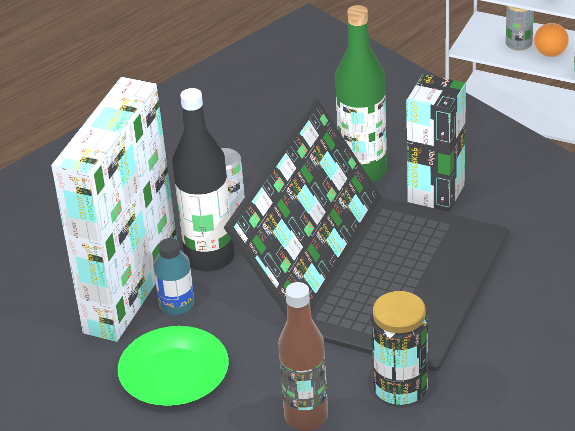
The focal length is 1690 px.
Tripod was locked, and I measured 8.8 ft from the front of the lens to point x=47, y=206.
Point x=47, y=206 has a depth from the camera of 8.8 ft.
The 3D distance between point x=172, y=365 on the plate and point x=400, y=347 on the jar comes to 1.1 ft.
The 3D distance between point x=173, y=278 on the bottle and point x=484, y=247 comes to 1.5 ft.
